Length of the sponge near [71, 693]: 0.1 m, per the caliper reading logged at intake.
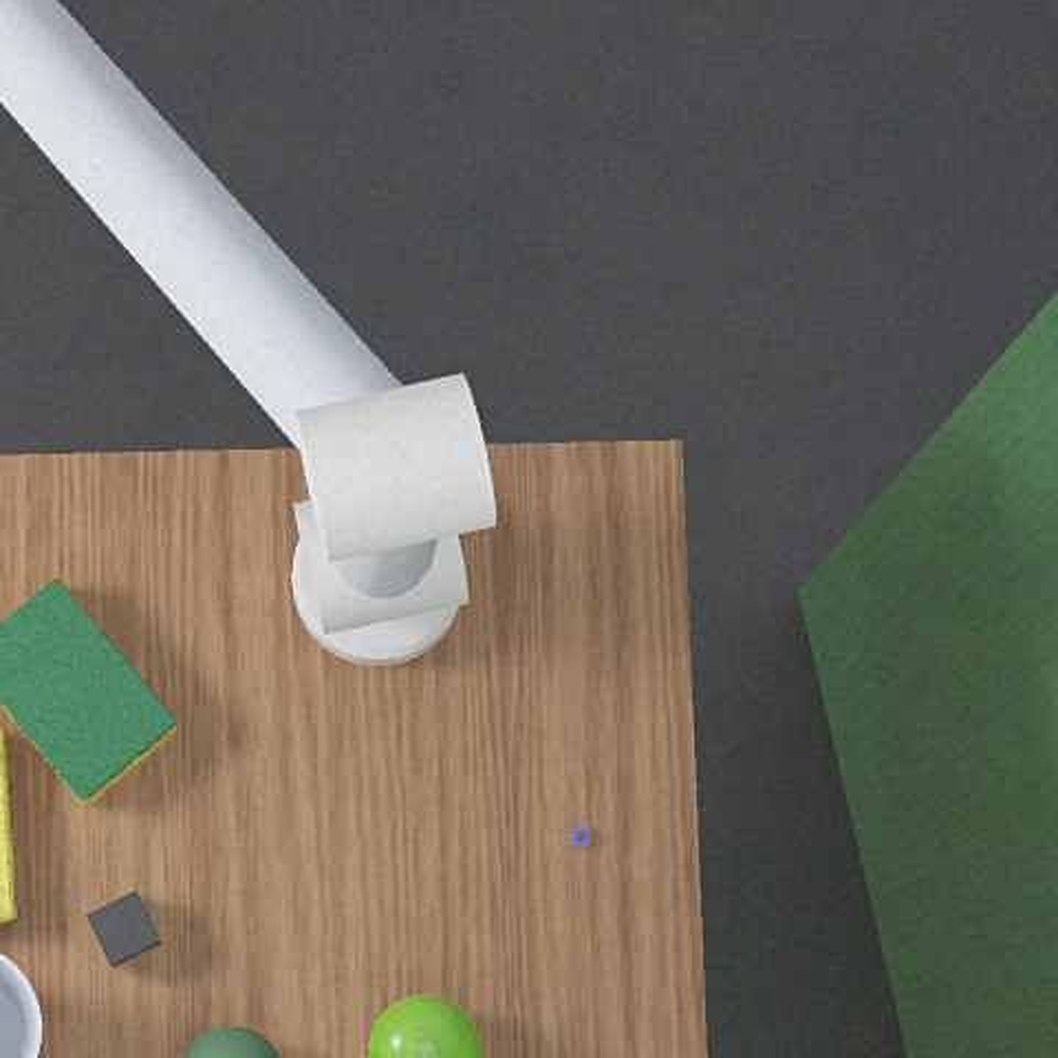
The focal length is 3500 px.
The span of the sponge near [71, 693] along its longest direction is 0.1 m.
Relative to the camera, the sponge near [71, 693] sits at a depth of 1.8 m.
